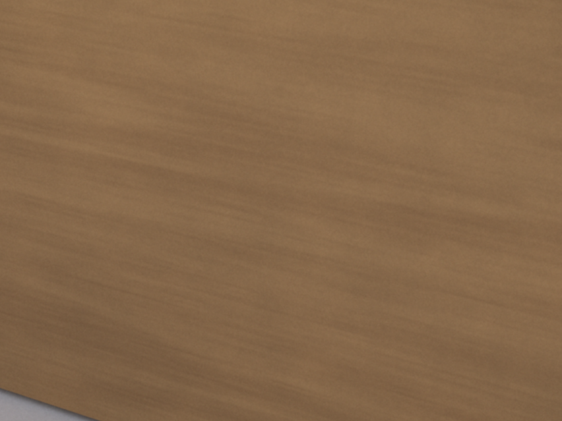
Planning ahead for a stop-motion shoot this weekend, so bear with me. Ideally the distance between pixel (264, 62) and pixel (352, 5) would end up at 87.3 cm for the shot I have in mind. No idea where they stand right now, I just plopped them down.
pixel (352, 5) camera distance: 20.6 cm.
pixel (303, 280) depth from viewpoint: 24.9 cm.
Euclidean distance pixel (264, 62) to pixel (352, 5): 2.6 cm.
